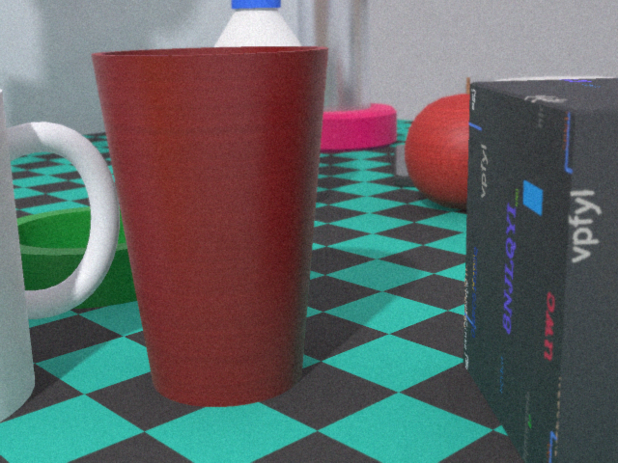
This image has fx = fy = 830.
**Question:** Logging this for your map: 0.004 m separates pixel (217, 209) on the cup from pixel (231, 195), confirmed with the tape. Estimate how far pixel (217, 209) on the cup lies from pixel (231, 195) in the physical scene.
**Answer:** It comes to 0.004 m.

